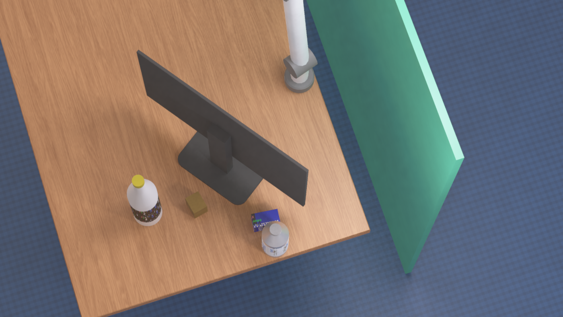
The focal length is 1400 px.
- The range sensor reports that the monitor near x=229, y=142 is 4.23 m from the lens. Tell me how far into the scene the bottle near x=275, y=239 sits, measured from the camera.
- Approx. 4.27 m
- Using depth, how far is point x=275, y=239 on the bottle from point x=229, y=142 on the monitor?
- Approx. 0.33 m
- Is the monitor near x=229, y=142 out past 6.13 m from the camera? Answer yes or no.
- No
